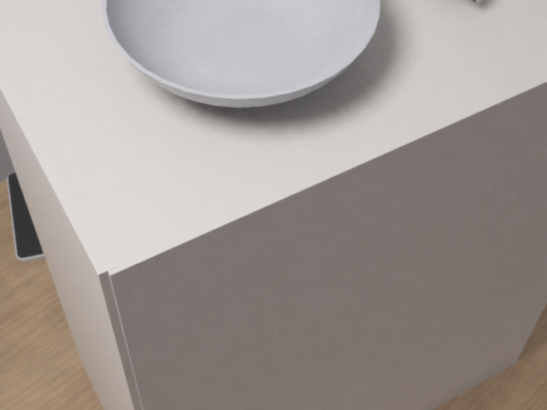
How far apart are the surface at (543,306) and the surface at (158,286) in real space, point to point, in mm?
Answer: 600 mm
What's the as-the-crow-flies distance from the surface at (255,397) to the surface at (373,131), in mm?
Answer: 298 mm
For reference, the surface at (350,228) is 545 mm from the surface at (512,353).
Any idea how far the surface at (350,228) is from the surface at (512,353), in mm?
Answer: 545 mm
